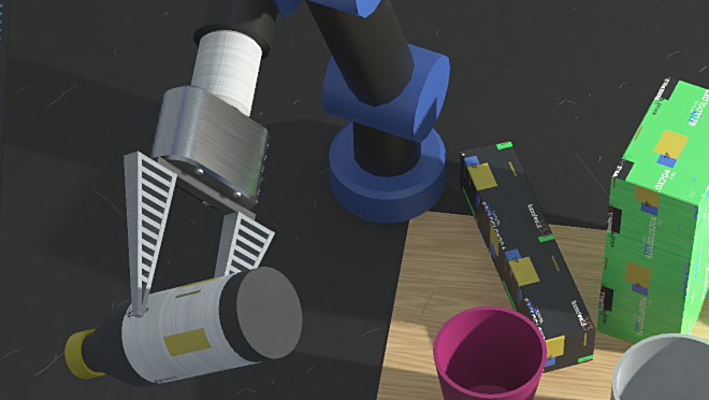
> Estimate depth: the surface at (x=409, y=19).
1.88m.
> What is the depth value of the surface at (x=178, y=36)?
1.88m.
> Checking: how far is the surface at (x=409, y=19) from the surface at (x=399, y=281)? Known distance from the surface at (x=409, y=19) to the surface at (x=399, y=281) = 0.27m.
0.27m.
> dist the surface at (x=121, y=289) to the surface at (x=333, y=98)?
0.21m.
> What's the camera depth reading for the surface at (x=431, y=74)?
1.67m.
